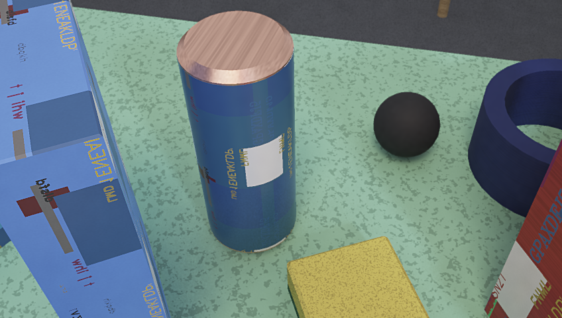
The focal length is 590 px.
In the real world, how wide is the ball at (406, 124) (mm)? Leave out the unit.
41
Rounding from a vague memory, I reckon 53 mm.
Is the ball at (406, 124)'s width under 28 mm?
No.
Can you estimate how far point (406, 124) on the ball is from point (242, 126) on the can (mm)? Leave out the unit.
136
